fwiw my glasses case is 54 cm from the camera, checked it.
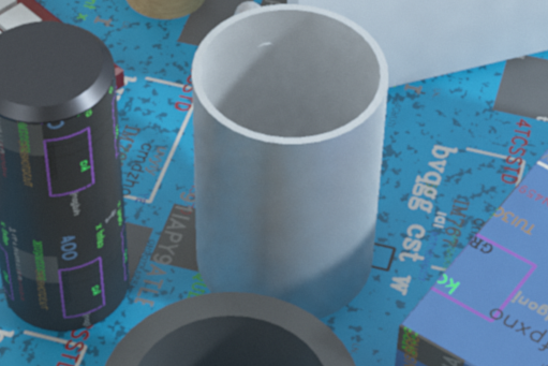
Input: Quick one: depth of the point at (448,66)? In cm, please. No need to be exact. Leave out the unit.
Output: 86
